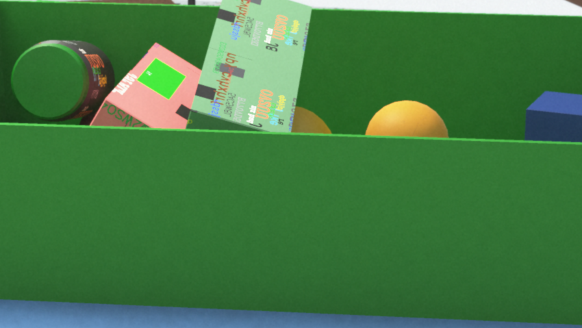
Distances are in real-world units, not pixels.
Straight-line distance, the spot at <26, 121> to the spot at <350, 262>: 513 millimetres.
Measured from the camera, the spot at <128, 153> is 945 millimetres away.
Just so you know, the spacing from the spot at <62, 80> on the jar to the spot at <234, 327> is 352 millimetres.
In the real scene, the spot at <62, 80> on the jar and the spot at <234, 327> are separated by 352 millimetres, point to point.
